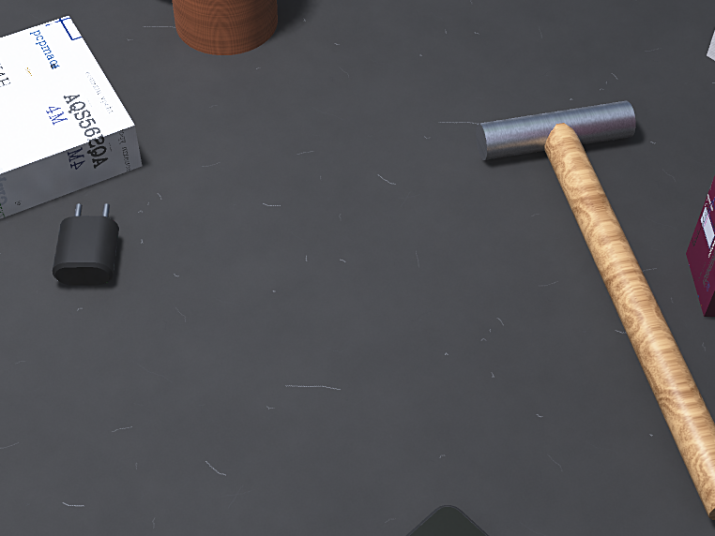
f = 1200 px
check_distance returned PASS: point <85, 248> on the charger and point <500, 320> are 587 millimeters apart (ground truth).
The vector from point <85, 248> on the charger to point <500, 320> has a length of 587 millimeters.
